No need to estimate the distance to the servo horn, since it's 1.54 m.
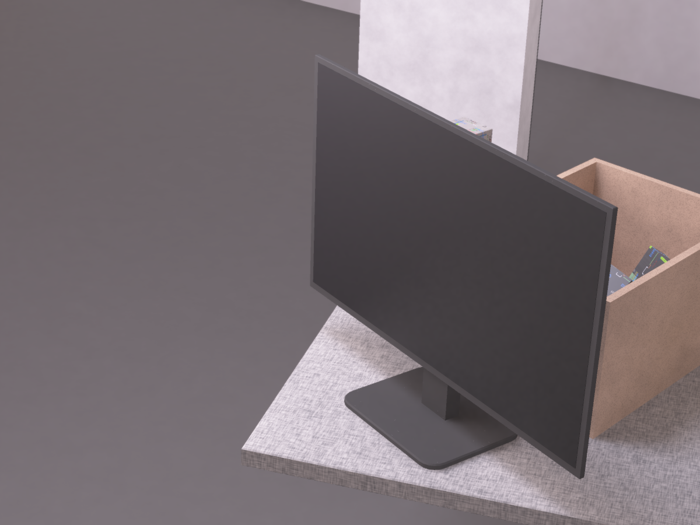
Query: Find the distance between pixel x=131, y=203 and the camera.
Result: Roughly 4.53 m.
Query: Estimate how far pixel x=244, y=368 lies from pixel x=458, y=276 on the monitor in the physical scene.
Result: Around 1.78 m, point to point.
